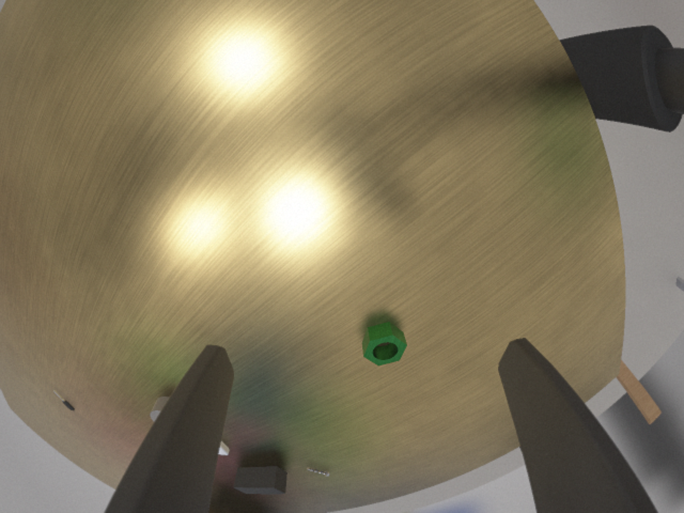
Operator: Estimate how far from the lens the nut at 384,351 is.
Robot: Looks like 185 millimeters.
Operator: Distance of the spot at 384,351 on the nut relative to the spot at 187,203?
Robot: I get 157 millimeters.
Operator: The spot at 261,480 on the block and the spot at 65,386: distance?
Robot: Straight line: 332 millimeters.
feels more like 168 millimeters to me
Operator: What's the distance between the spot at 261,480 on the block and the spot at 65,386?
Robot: Around 332 millimeters, point to point.
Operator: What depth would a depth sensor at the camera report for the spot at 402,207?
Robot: I'd estimate 145 millimeters.
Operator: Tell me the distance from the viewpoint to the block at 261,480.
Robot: Approximately 275 millimeters.
